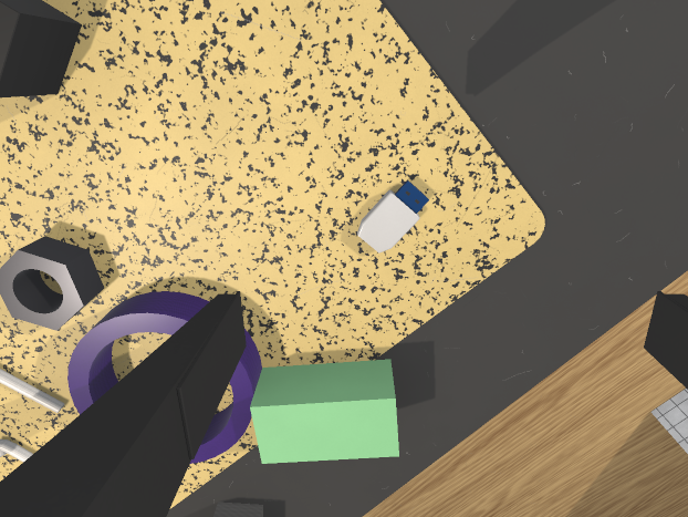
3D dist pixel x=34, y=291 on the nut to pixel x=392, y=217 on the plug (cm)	18.7
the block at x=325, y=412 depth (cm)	22.8
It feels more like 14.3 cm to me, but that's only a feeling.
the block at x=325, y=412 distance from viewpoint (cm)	22.8
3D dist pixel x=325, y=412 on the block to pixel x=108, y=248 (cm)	13.9
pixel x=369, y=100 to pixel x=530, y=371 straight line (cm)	17.4
